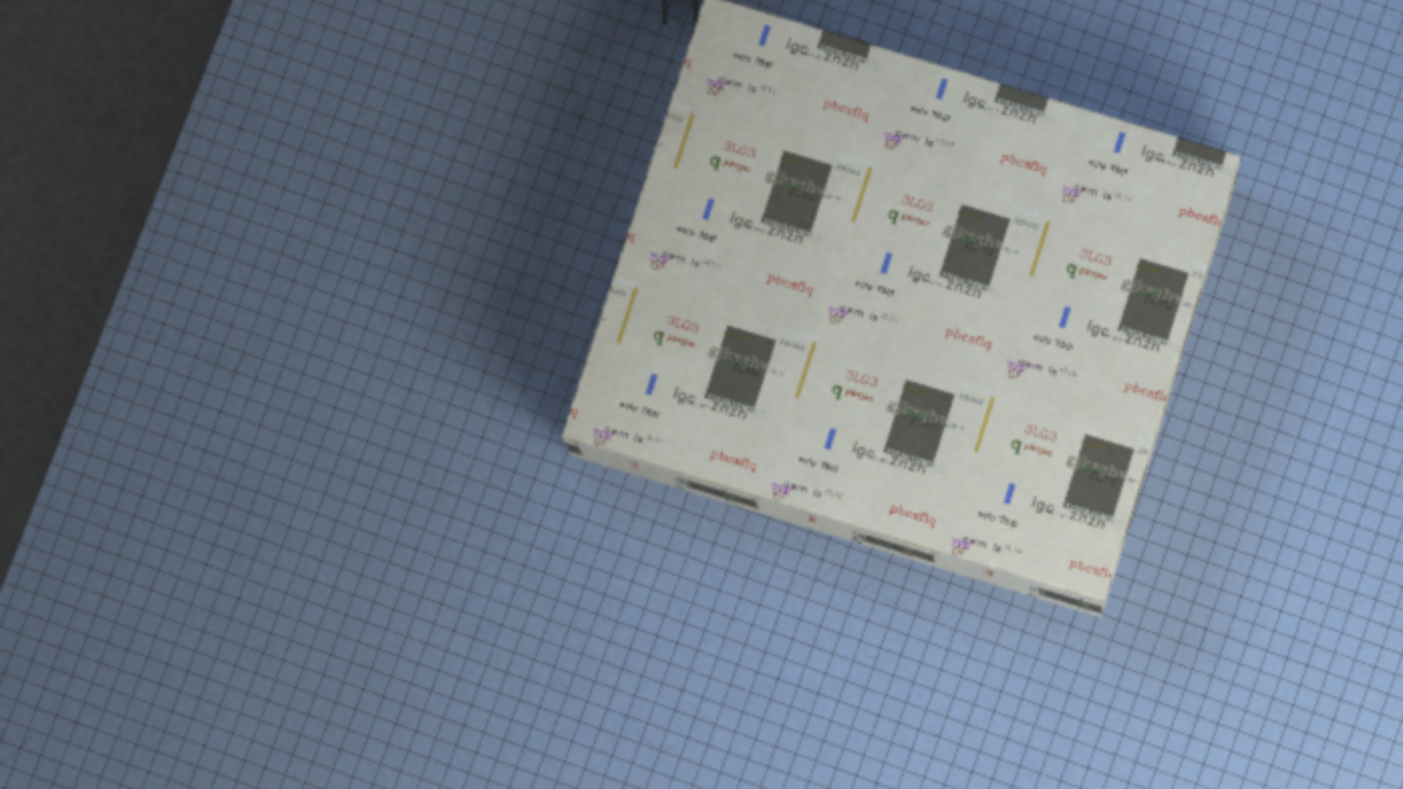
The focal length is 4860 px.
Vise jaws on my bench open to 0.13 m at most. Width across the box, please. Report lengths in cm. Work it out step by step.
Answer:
Depth ~ 194.1 cm
Edge pixels: (631, 221), (1170, 386)
Size in pixels = sqrt((1170 - 631)**2 + (386 - 221)**2) = 564 px
Physical size = depth * size in pixels / focal length = 194.1 * 564 / 4860 = 22.5 cm
